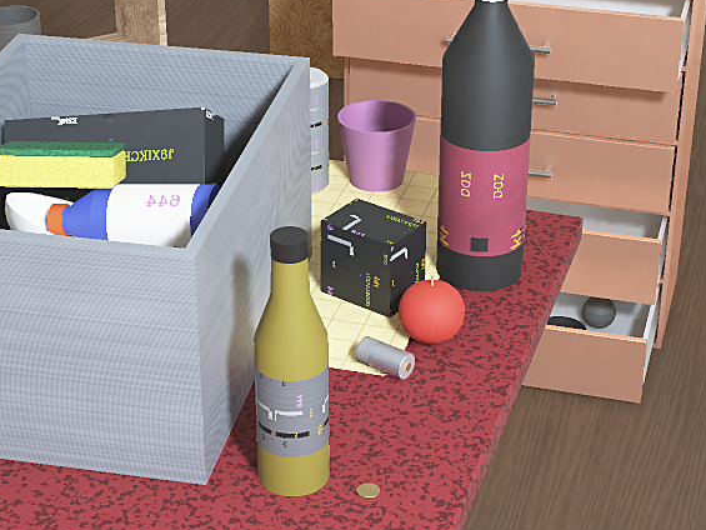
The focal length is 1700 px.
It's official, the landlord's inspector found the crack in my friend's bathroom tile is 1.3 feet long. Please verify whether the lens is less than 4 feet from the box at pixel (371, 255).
no
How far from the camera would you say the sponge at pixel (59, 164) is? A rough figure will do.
5 feet
